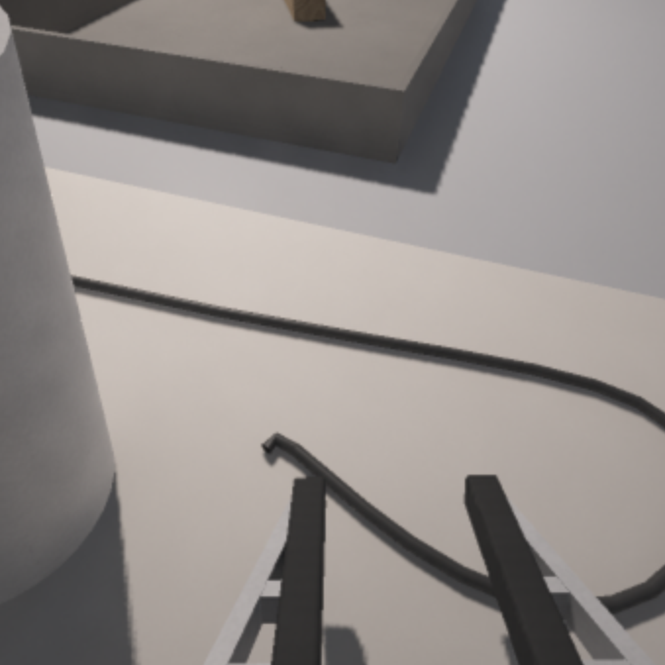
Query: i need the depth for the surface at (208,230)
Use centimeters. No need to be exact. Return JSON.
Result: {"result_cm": 20}
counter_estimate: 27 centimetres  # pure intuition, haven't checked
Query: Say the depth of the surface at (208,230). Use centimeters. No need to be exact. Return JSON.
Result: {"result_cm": 20}
